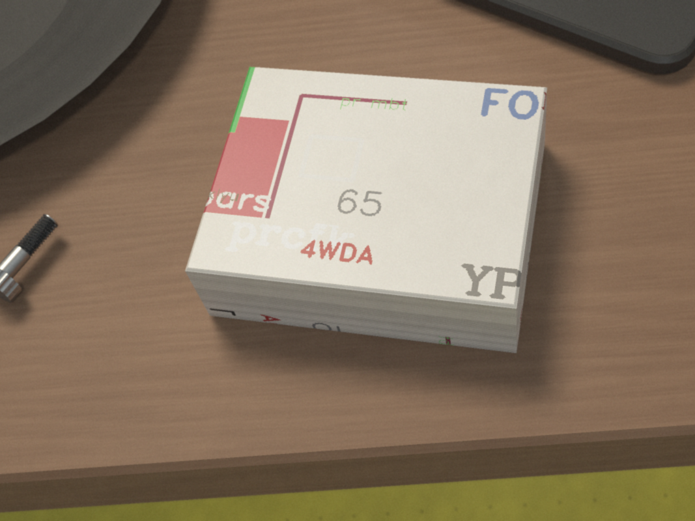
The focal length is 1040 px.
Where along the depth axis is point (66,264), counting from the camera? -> About 0.323 meters.
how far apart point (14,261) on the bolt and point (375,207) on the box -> About 0.113 meters.
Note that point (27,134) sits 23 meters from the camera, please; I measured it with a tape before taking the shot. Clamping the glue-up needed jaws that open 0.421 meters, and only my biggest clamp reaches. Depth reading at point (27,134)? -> 23 meters can't be right. It looks like about 0.352 meters.
